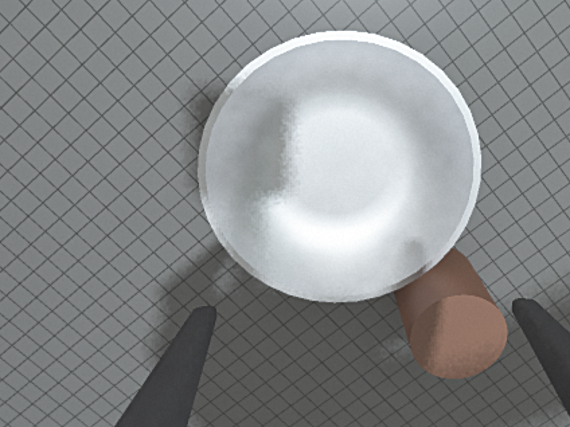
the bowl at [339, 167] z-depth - 244 millimeters
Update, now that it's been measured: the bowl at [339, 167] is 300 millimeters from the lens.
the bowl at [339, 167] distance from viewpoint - 300 millimeters
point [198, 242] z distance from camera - 324 millimeters
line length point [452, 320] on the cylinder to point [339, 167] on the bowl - 96 millimeters
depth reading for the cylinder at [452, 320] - 272 millimeters
